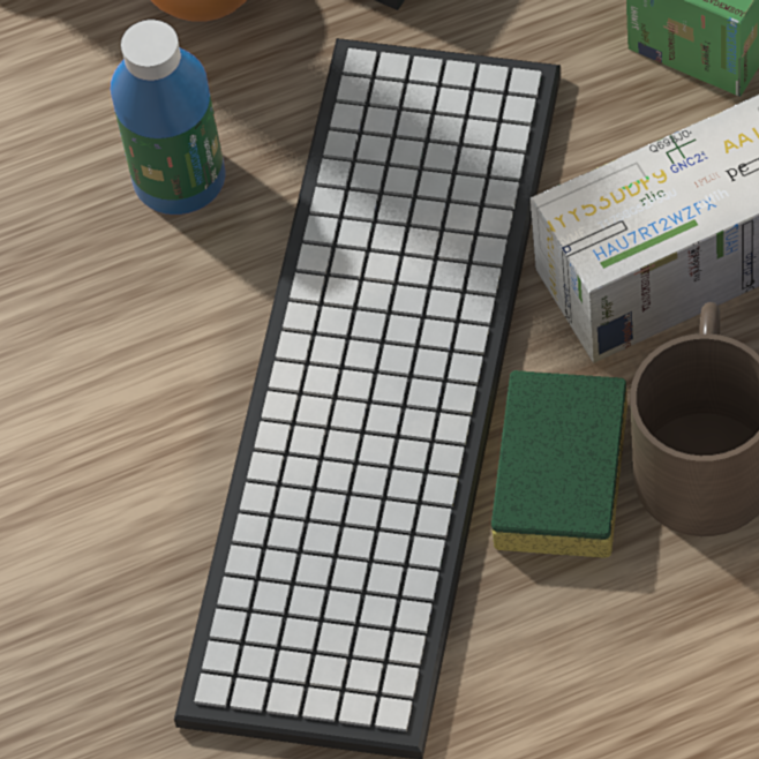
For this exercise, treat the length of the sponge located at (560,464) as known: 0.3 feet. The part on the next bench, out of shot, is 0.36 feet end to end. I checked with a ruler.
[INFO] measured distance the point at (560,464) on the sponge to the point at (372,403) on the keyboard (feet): 0.3
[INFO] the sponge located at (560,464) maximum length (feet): 0.3
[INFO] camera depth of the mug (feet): 6.2
